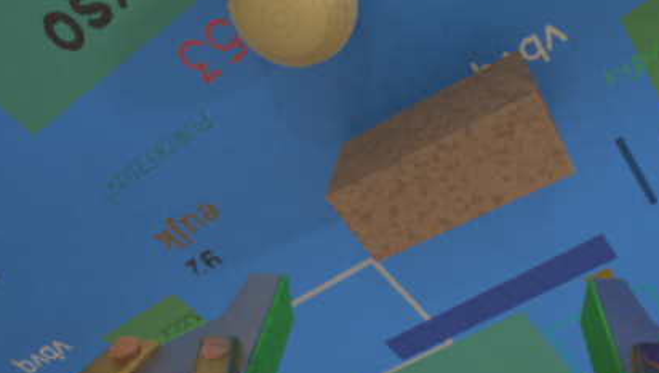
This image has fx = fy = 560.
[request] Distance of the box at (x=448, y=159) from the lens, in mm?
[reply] Approx. 149 mm
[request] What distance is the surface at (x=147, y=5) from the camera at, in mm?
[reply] Approx. 181 mm
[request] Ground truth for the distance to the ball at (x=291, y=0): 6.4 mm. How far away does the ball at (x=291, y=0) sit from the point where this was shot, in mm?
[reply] 6.4 mm can't be right. It looks like about 139 mm.
